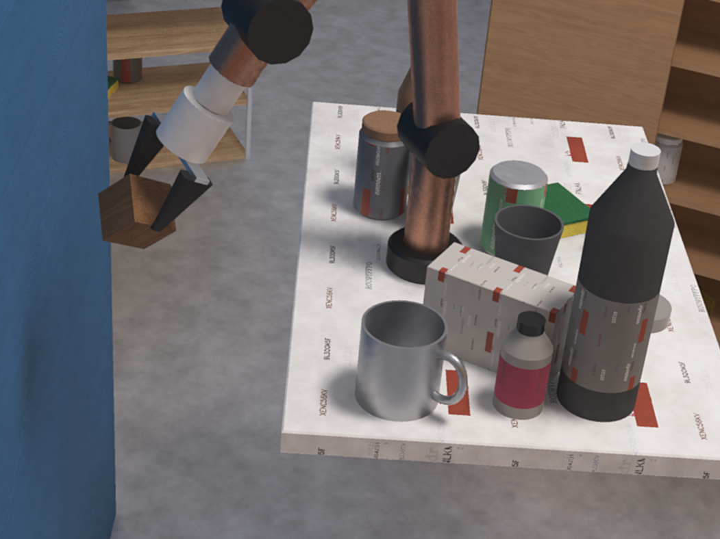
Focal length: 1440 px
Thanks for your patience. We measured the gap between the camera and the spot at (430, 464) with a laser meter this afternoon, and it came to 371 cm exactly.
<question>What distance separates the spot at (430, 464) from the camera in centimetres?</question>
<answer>371 cm</answer>
